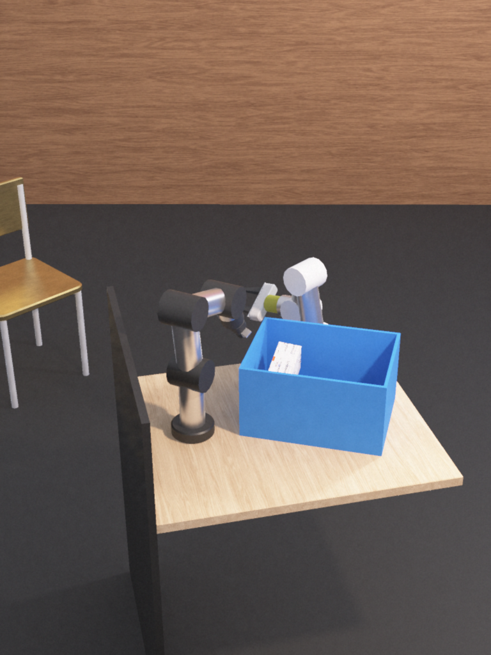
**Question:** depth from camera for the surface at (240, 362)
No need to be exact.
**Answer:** 467 cm

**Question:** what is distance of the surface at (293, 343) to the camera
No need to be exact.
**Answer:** 295 cm

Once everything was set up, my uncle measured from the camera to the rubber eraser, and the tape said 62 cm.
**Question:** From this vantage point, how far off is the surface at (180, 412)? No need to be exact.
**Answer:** 276 cm

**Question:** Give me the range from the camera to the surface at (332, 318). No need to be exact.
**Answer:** 504 cm

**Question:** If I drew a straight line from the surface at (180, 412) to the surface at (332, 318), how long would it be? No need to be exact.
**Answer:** 237 cm

